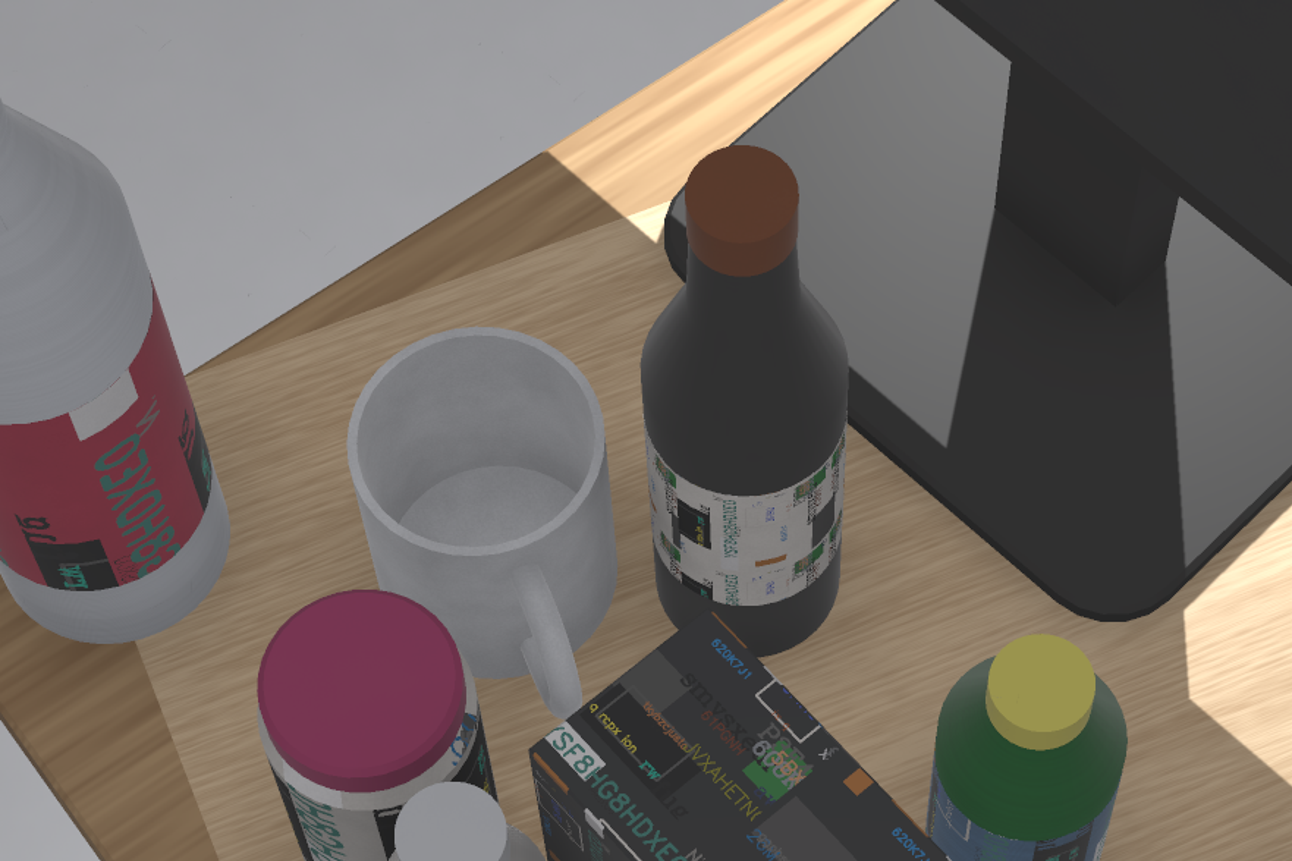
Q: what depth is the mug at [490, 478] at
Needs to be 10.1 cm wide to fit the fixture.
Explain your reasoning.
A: Physical span ≈ 7.5 cm
Opposite edges: (367, 538), (612, 513)
Span in pixels = √((612 − 367)² + (538 − 513)²) = 246 px
Focal length ≈ 3380 px
Distance = focal length × physical span / span in pixels = 3380 × 7.5 / 246 = 103.0 cm
